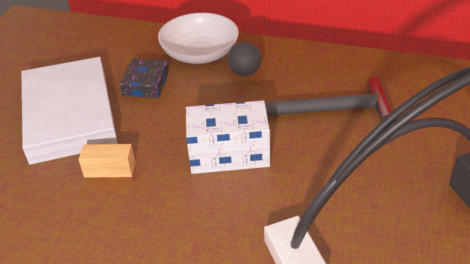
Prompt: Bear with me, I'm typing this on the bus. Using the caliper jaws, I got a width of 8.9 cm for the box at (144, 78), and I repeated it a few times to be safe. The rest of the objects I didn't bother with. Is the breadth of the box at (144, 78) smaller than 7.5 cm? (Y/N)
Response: N

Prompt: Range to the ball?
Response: 123.7 cm

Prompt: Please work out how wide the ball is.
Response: 7.2 cm

